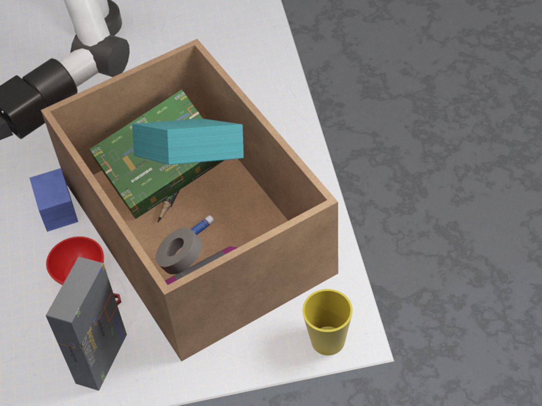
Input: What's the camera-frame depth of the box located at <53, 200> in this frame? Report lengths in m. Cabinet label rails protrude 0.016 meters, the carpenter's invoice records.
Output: 1.5
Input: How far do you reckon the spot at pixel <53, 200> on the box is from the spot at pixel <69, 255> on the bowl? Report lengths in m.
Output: 0.09
